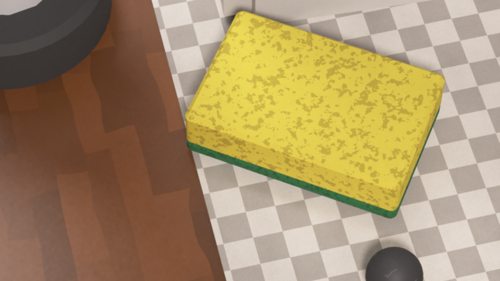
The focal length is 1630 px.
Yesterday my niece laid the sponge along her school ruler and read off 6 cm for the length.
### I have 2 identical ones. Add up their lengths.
12 cm

